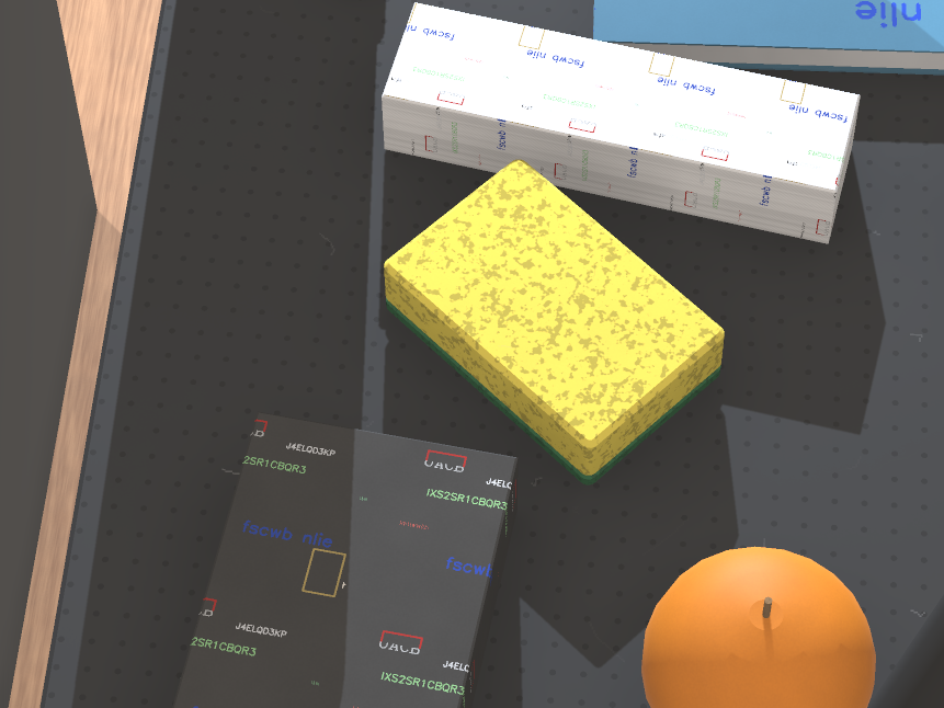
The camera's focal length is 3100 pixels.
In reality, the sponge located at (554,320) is 75 mm wide.
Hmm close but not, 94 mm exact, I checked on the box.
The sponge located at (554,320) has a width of 94 mm.
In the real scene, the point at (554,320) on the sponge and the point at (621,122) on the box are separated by 110 mm, point to point.
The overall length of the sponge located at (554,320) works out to 140 mm.
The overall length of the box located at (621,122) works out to 220 mm.
